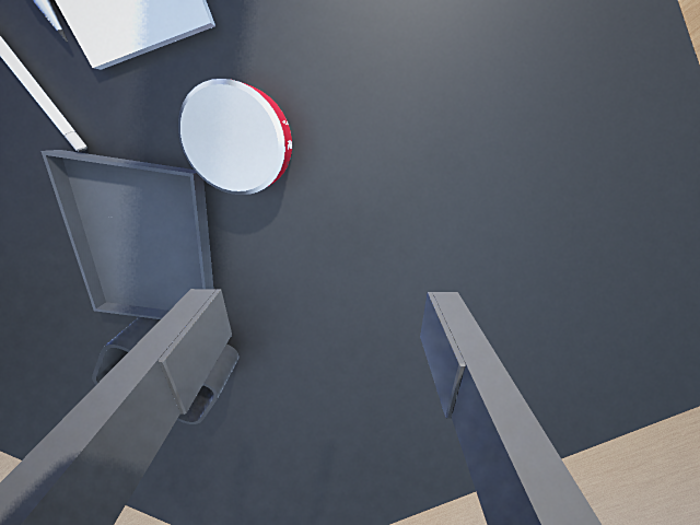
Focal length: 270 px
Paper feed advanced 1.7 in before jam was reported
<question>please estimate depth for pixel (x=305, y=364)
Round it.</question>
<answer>That's 14 in.</answer>
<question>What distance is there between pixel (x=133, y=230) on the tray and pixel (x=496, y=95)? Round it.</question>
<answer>roughly 14 in</answer>
